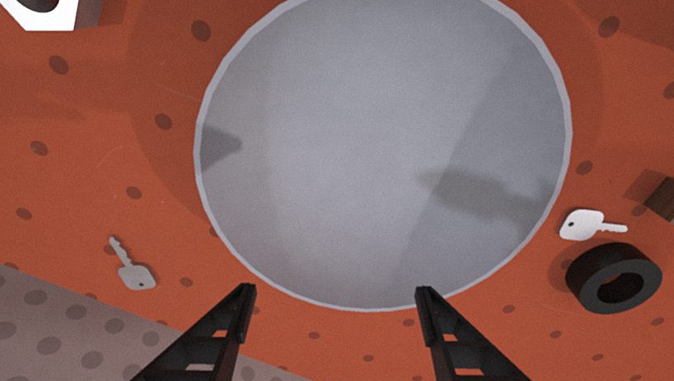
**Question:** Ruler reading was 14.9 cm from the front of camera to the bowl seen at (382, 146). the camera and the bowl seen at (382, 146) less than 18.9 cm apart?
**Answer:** yes

